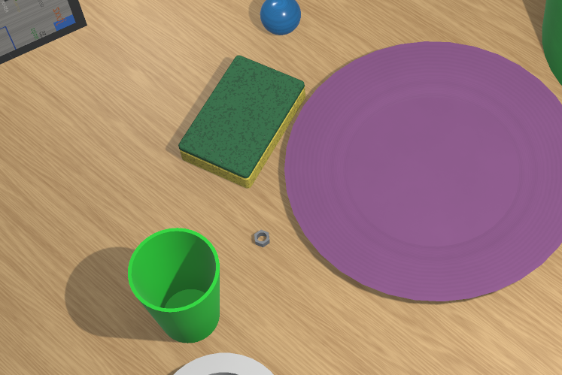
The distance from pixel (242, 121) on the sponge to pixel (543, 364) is 34.6 cm.
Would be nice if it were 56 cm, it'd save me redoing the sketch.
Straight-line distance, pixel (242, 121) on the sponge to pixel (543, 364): 34.6 cm.
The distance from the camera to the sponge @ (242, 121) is 112.7 cm.
